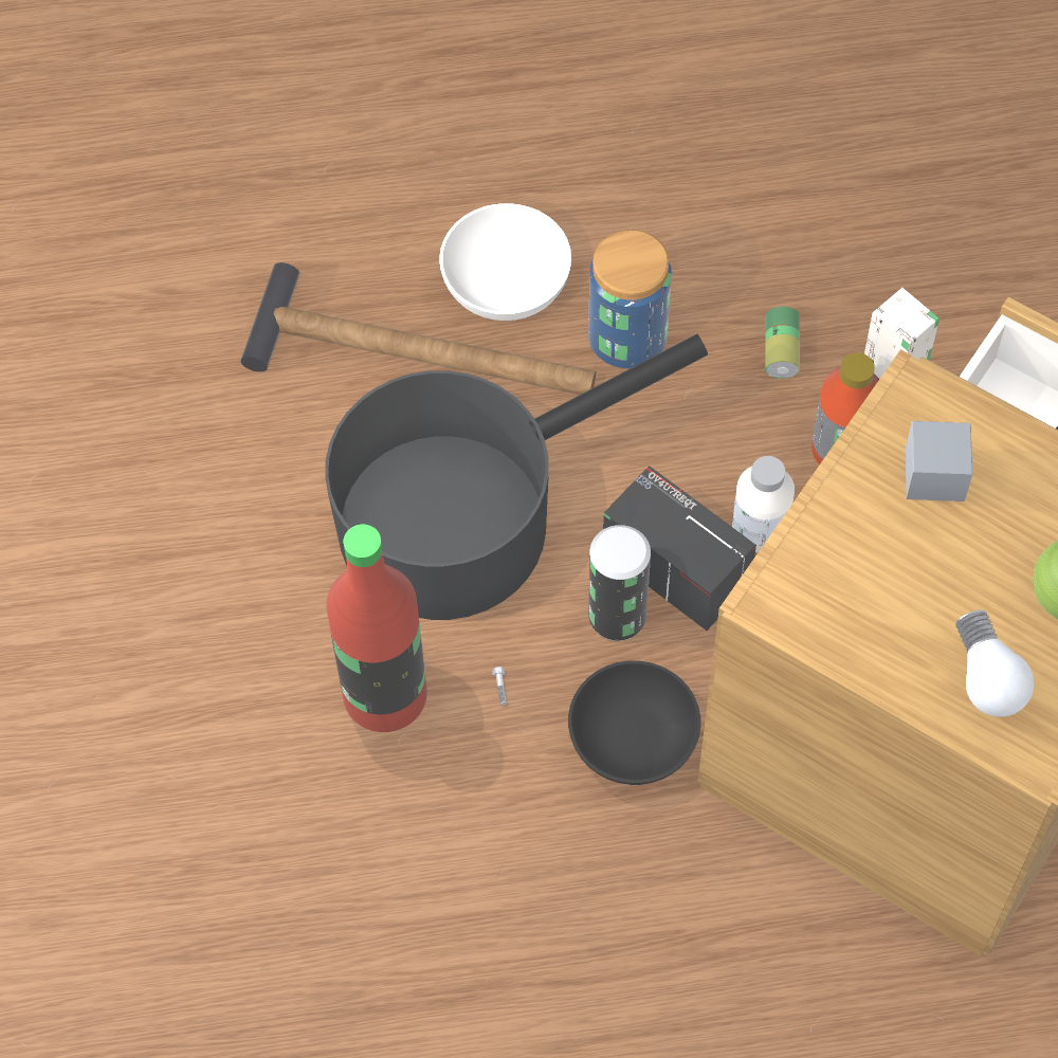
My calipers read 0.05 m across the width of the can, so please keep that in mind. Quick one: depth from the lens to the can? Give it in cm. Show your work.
Physical size = 5.0 cm (from the question)
Edges: (590, 582), (648, 583)
Size in pixels = √((648 − 590)² + (583 − 582)²) = 58 px
Focal length ≈ 2590 px
Depth = focal length × physical size / size in pixels = 2590 × 5.0 / 58 = 223.3 cm
